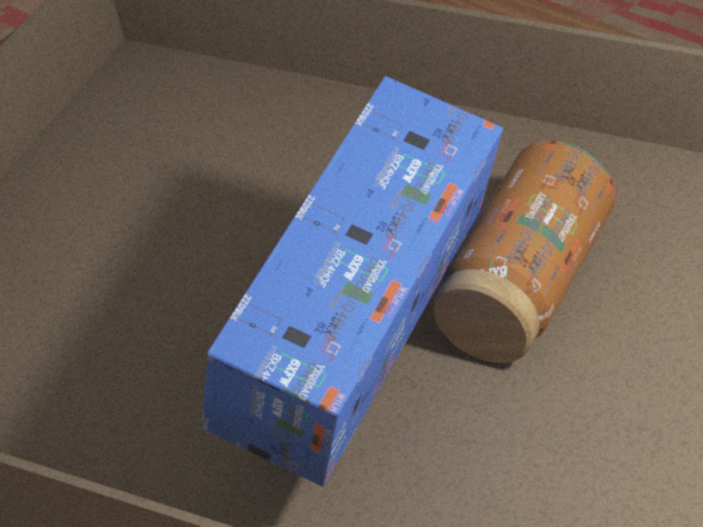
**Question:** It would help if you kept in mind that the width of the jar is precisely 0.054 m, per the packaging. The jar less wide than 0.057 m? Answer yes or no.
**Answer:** Yes.

